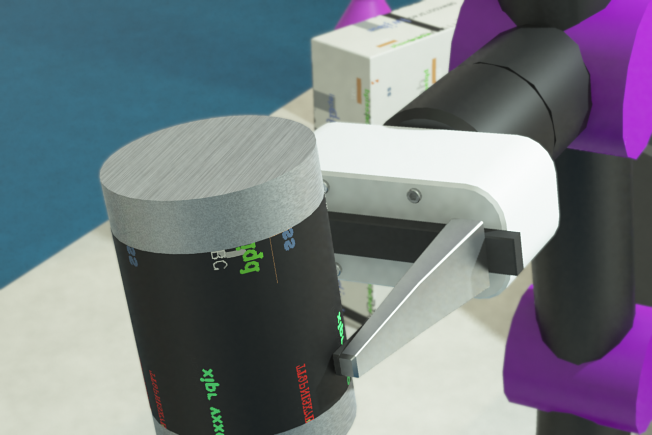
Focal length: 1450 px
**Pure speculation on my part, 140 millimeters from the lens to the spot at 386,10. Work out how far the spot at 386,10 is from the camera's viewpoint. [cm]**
132.6

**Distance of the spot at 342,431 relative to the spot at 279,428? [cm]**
2.3

